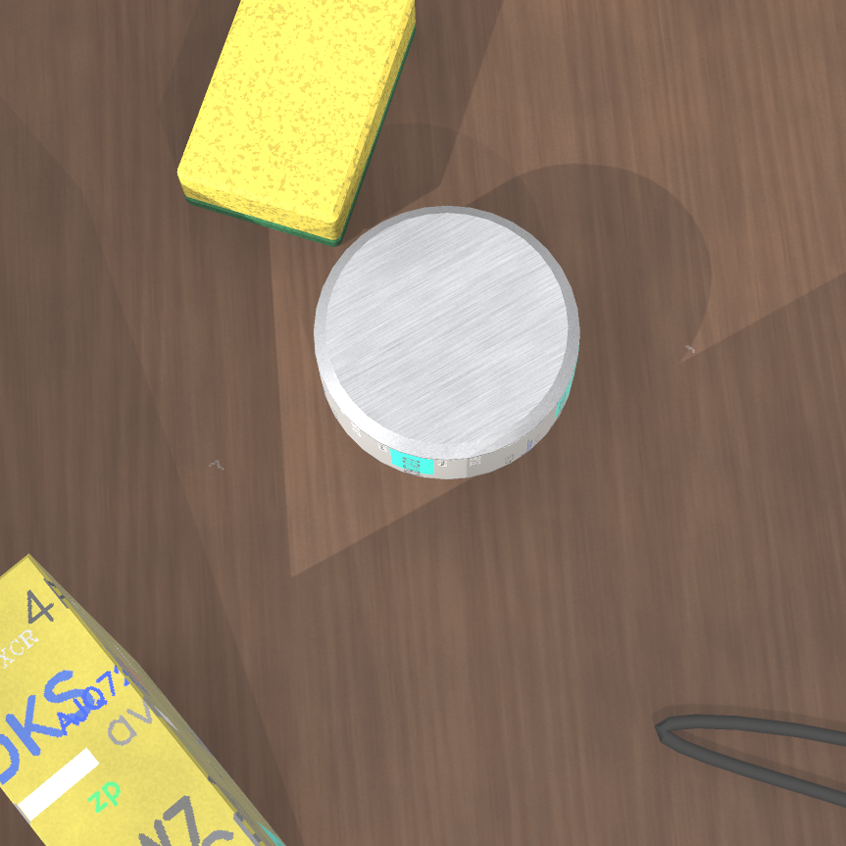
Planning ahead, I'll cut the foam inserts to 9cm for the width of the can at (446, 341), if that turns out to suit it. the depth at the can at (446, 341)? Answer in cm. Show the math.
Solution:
Actual size ≈ 8.4 cm
Edge pixels: (315, 342), (578, 342)
Apparent size = 578 − 315 = 263 px
Focal length ≈ 2080 px
Depth = focal length × actual size / apparent size = 2080 × 8.4 / 263 = 66.4 cm
